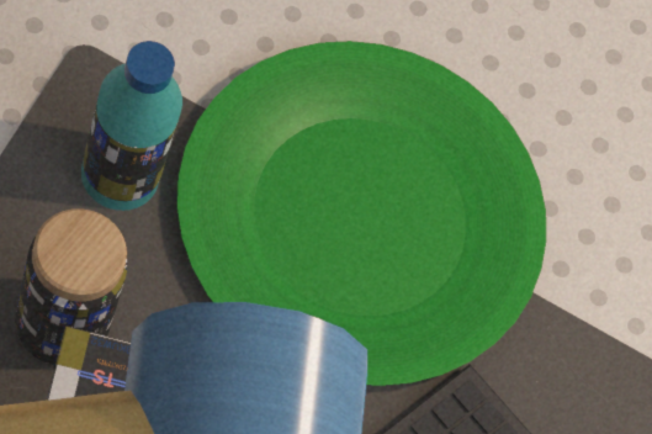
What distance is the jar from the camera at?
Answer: approx. 1.53 meters
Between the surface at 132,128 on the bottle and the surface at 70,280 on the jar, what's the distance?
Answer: approx. 0.12 meters
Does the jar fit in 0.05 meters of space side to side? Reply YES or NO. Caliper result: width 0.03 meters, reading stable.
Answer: YES
